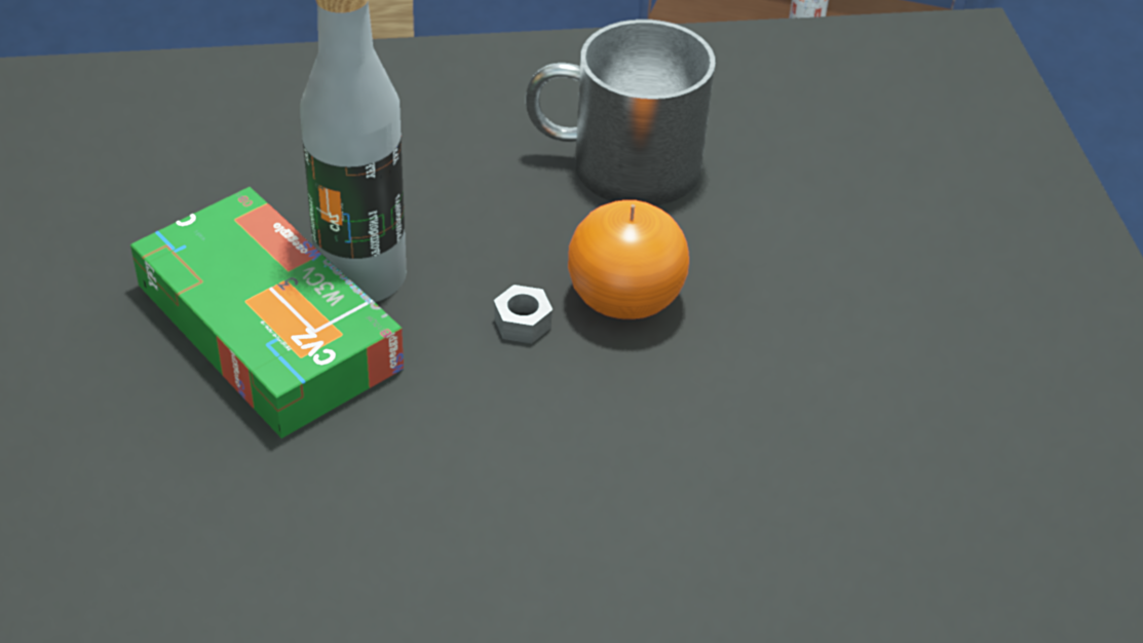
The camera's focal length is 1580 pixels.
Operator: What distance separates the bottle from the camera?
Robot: 931 millimeters
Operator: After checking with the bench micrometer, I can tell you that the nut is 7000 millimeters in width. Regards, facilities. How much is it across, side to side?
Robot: 7000 millimeters can't be right. It looks like about 35 millimeters.
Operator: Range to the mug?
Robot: 1043 millimeters
